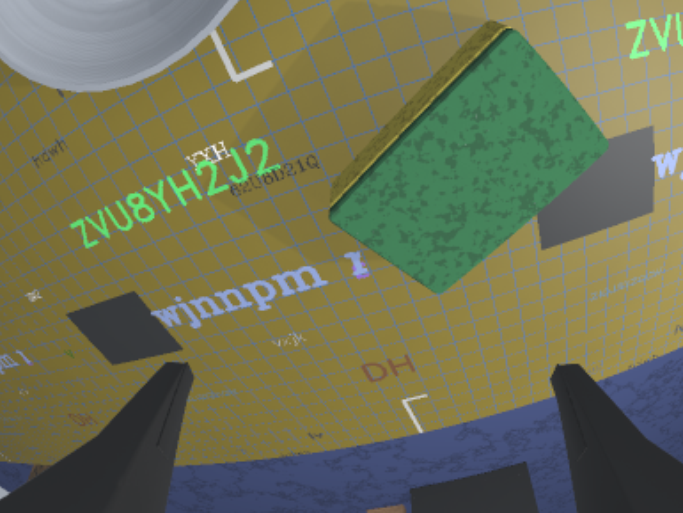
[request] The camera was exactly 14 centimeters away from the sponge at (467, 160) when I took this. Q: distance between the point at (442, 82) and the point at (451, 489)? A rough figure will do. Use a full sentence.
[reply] Taking depth into account, the point at (442, 82) and the point at (451, 489) are 195 centimeters apart.
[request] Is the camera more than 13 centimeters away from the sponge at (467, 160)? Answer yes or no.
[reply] yes
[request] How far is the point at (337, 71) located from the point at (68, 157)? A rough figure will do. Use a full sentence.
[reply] As the crow flies, the point at (337, 71) to the point at (68, 157) is 13 centimeters.
